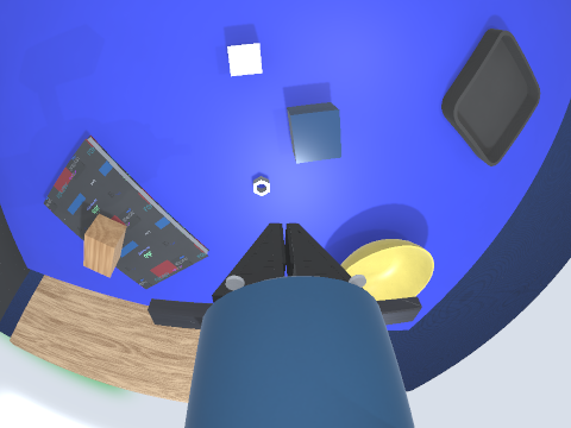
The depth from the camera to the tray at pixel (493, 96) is 0.256 metres.
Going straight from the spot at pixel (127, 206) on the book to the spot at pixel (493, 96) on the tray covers 0.518 metres.
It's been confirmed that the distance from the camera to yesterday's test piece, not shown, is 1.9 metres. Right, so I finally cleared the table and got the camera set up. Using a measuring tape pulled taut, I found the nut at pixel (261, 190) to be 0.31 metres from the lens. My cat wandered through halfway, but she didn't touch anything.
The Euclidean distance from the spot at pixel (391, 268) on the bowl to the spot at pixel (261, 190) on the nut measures 0.271 metres.
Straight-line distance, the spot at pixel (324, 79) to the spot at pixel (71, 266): 0.524 metres.
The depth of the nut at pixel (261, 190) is 0.31 metres.
